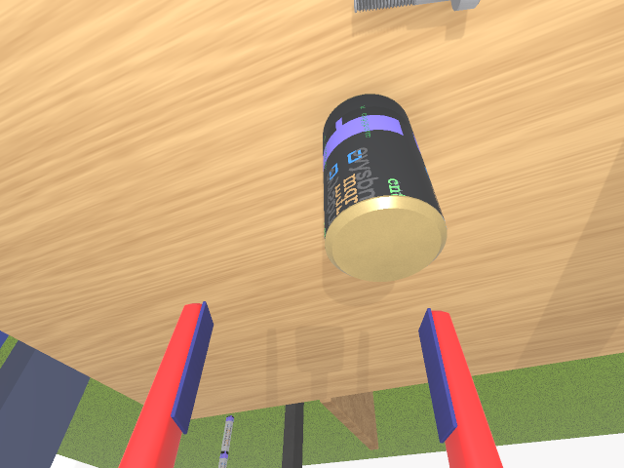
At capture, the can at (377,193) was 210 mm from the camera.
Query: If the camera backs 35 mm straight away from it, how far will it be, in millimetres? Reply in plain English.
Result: That comes to 245 mm.
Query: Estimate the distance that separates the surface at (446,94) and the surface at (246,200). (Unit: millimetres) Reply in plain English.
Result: 212 mm
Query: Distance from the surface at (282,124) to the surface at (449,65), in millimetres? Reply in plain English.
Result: 143 mm
